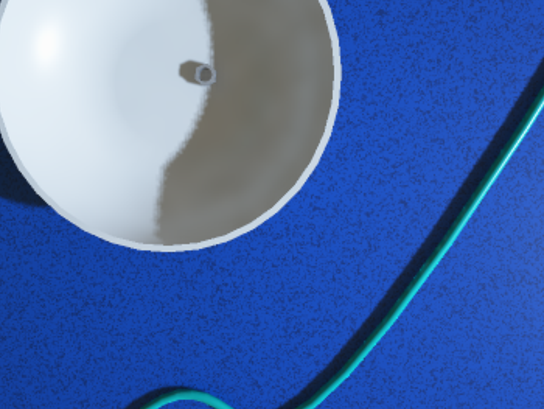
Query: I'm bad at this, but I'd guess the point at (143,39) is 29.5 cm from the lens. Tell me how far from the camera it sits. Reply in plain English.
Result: 26.4 cm or so.
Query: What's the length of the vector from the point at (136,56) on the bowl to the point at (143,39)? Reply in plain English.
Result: The distance is about 0.9 cm.
